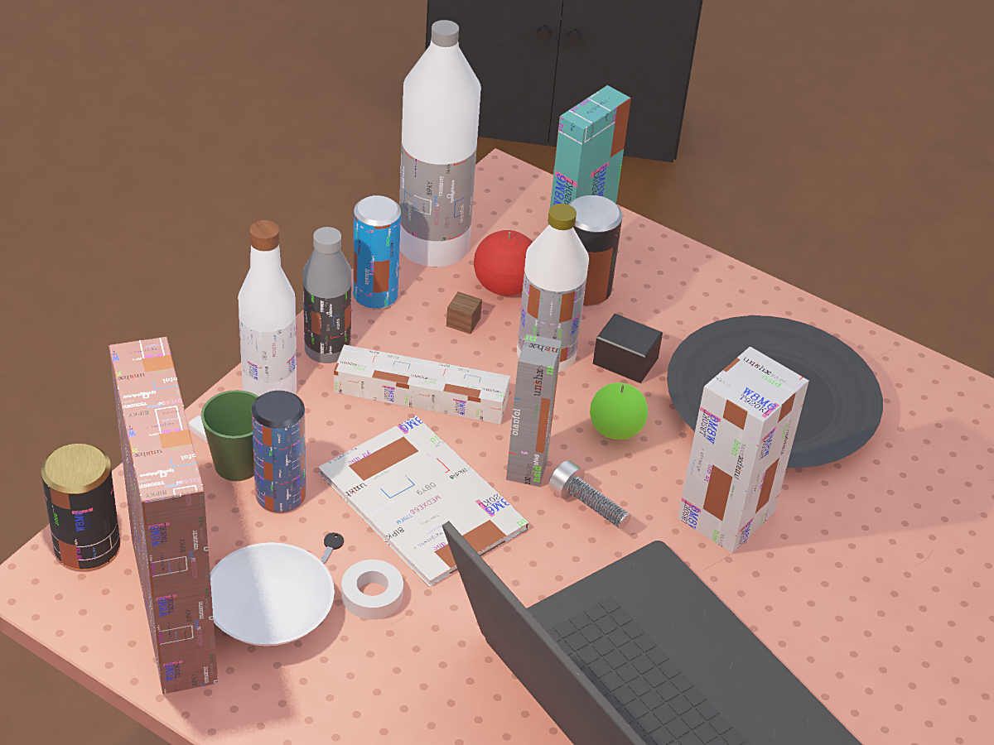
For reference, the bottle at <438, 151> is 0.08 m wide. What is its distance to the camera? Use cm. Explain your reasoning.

True span = 8.0 cm, as given
Edge pixels: (402, 141), (476, 144)
Span in pixels = √((476 - 402)² + (144 - 141)²) = 74 px
Focal length ≈ 1790 px
Distance = focal length × true span / span in pixels = 1790 × 8.0 / 74 = 193.5 cm
